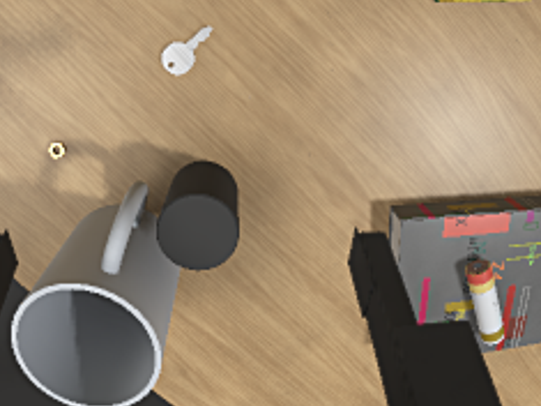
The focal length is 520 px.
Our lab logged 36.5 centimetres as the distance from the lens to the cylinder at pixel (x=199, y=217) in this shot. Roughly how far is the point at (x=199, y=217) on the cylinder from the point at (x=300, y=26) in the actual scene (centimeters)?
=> around 17.8 centimetres
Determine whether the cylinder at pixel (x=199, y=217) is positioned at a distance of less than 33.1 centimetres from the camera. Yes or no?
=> no
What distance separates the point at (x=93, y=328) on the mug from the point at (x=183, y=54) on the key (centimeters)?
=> around 24.8 centimetres
